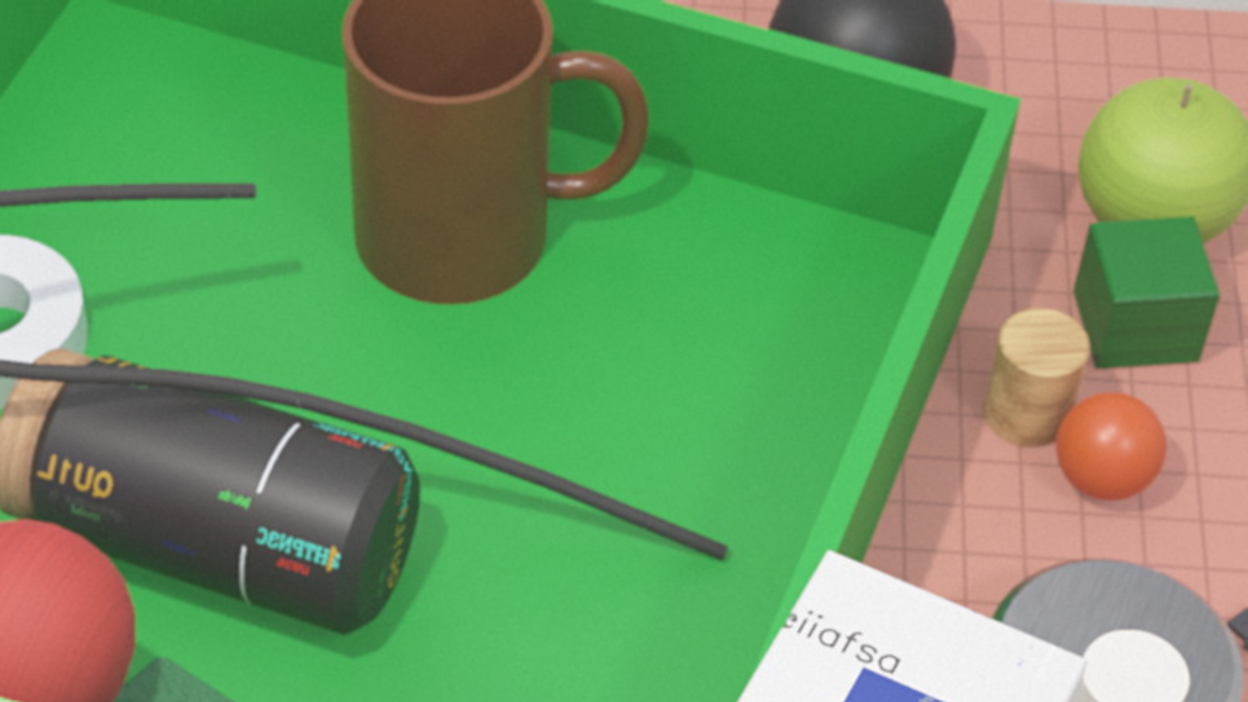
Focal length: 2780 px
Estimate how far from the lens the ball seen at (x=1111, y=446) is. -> Looks like 0.97 metres.
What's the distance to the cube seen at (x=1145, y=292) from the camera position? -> 1.006 metres from the camera.
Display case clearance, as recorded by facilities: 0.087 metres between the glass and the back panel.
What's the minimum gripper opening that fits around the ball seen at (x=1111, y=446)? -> About 0.037 metres.
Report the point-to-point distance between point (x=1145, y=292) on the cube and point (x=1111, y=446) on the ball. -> 0.071 metres or so.
